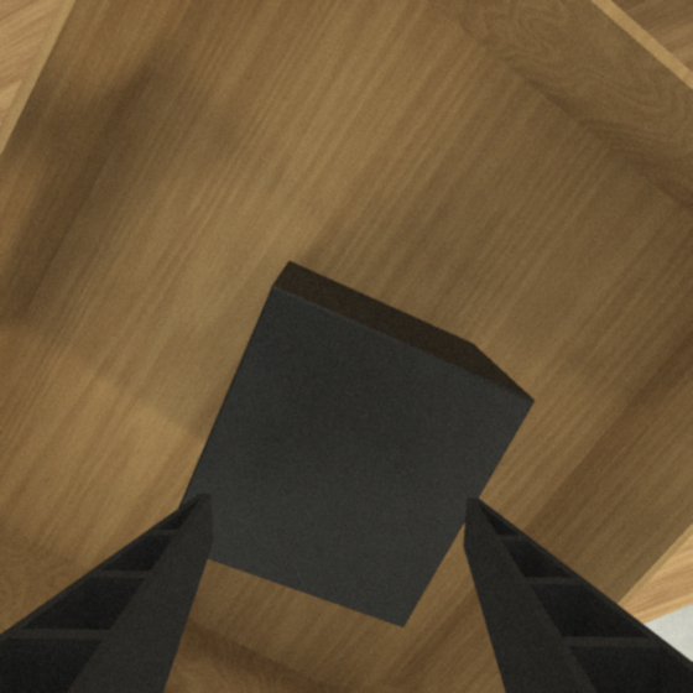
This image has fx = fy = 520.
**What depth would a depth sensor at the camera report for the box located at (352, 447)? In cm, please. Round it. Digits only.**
15

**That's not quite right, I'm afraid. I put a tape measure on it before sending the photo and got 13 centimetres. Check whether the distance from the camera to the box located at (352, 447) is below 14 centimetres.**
yes

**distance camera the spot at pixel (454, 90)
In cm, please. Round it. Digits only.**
16

